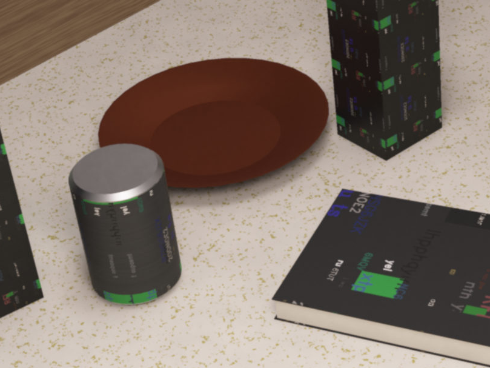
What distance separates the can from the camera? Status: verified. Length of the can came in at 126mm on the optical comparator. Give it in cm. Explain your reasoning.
Real span ≈ 12.6 cm (from the question)
Edge pixels: (109, 146), (145, 302)
Apparent span = √((145 − 109)² + (302 − 146)²) = 160 px
Focal length ≈ 1390 px
Depth = focal length × real span / apparent span = 1390 × 12.6 / 160 = 109.5 cm
